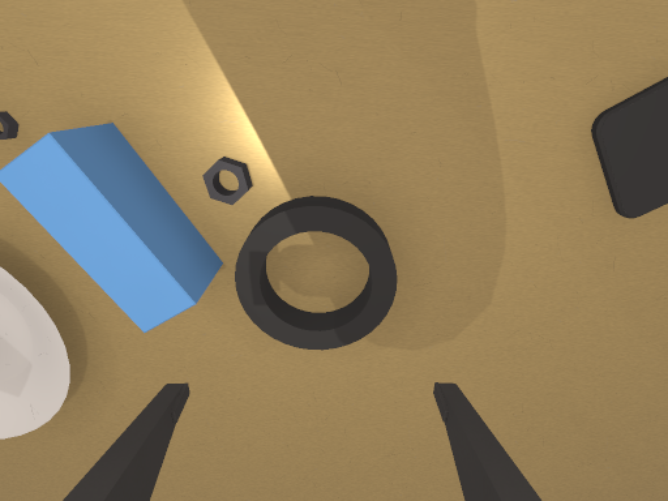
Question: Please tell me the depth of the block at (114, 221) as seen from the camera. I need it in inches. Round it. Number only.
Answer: 8

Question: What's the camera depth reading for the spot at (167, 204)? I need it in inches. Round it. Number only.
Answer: 10

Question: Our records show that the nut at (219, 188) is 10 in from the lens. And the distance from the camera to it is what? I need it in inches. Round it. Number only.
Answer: 10

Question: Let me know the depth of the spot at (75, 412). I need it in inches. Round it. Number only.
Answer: 14

